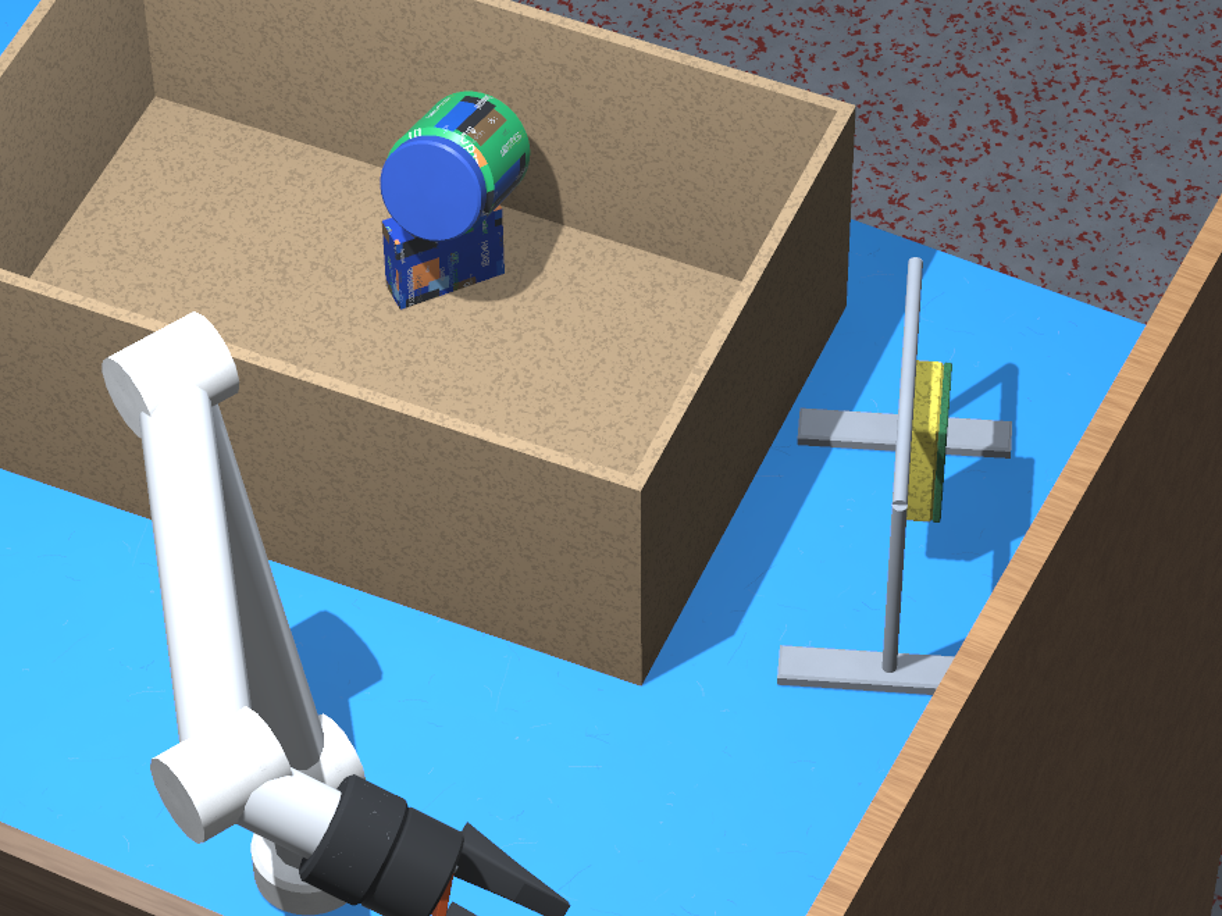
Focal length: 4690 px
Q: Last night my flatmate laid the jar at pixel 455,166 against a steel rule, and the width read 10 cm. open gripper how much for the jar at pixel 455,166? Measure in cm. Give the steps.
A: Actual span ≈ 10.0 cm (your figure)
Answer: 10.0 cm
